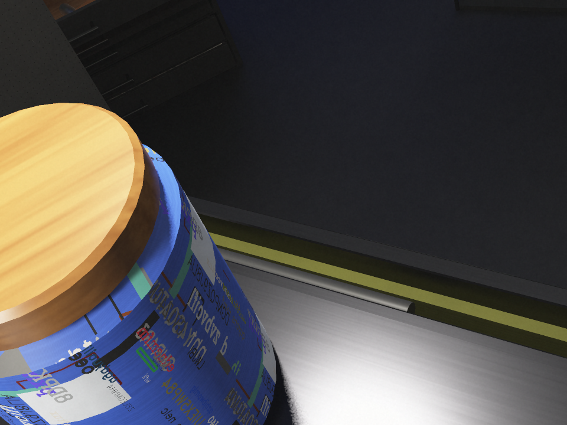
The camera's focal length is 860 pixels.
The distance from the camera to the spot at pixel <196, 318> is 252 mm.
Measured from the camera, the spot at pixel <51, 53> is 967 mm away.
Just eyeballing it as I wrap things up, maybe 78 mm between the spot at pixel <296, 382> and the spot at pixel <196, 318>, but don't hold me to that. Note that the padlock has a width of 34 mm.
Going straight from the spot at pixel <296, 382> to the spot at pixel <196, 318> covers 76 mm.
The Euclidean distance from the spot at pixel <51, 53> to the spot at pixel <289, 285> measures 694 mm.
